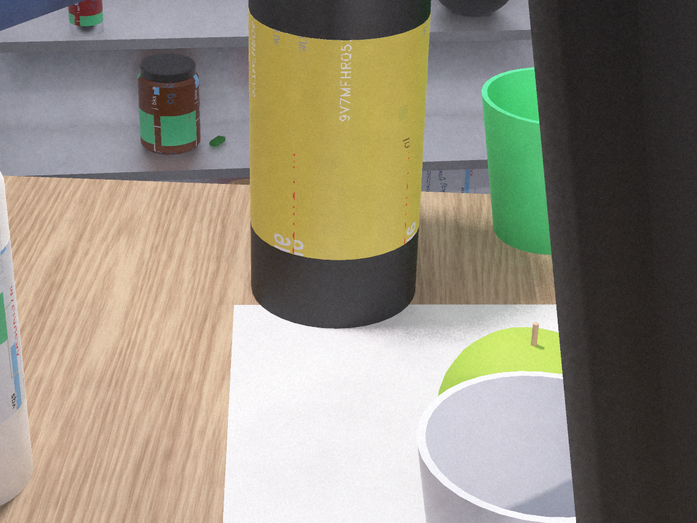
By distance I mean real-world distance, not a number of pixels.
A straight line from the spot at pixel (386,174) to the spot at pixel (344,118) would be 0.039 m long.
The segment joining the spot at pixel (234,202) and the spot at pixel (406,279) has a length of 0.154 m.
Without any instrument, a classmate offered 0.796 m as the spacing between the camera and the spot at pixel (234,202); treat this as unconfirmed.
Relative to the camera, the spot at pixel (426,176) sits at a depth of 2.224 m.
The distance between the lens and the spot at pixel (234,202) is 0.86 m.
